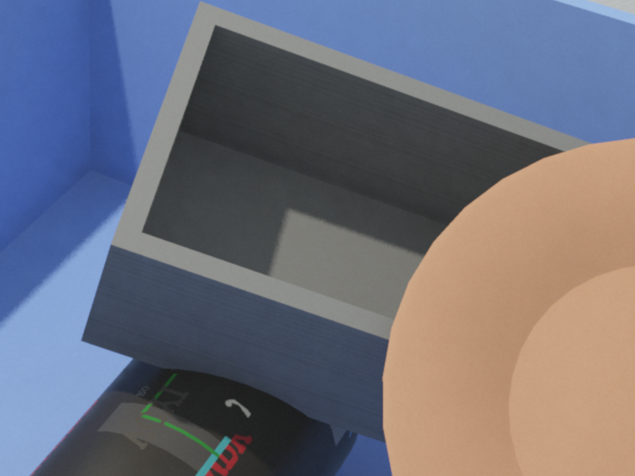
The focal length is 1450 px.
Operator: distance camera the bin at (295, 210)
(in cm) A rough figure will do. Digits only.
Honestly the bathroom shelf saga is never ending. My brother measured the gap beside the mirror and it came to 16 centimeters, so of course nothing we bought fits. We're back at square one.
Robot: 55
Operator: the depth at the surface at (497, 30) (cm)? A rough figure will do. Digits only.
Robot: 58
